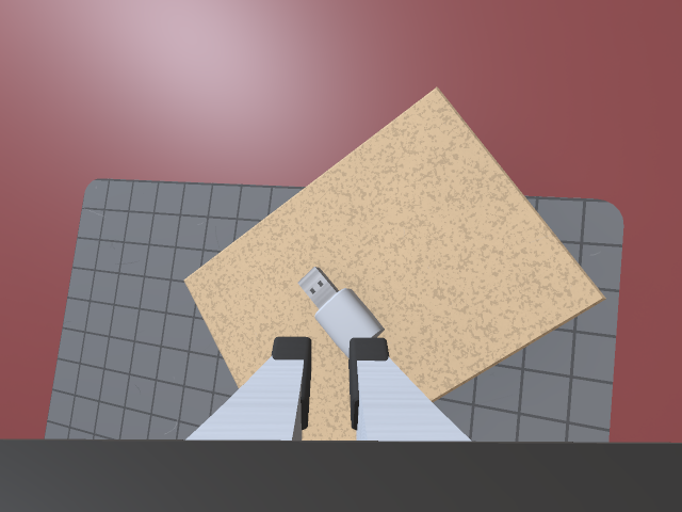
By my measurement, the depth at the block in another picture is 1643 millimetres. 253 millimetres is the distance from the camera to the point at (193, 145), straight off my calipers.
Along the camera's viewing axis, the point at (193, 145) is 253 millimetres out.
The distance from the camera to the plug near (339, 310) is 136 millimetres.
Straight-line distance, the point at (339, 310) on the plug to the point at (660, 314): 133 millimetres.
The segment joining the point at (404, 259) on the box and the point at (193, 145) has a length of 166 millimetres.
